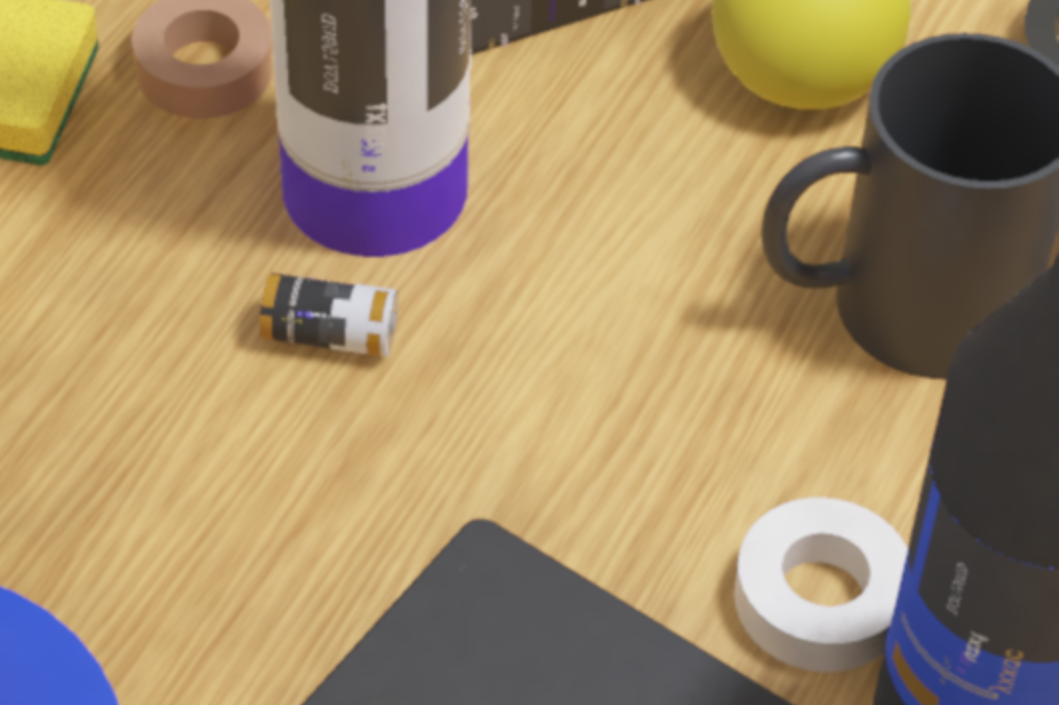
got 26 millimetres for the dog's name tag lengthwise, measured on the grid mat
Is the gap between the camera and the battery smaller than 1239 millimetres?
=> Yes
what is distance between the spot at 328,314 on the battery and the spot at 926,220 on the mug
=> 228 millimetres
